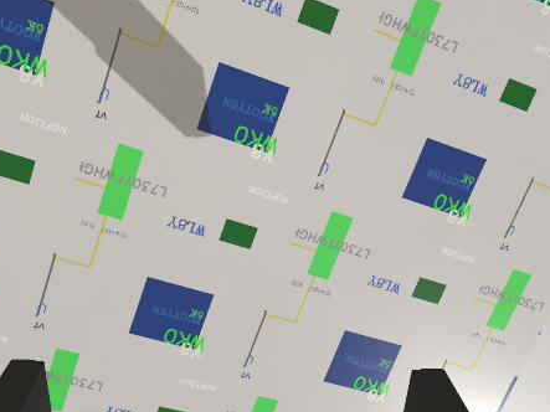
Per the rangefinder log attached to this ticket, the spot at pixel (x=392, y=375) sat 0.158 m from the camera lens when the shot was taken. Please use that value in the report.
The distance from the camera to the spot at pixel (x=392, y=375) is 0.158 m.
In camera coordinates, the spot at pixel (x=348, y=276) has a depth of 0.147 m.
